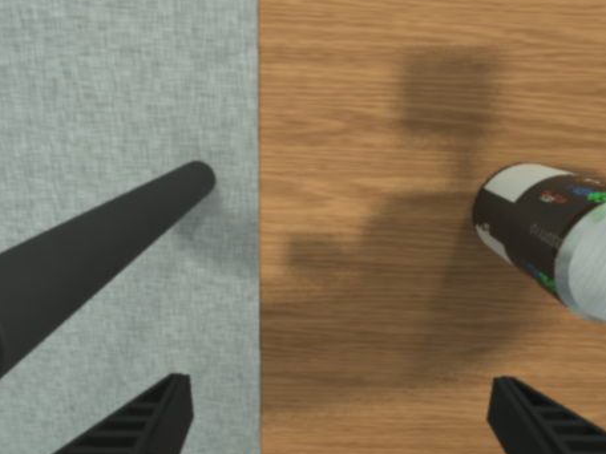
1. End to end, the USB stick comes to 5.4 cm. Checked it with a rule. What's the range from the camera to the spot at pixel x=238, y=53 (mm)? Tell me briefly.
It's 1027 millimetres away.
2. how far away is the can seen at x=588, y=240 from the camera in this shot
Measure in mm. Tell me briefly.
199 millimetres.
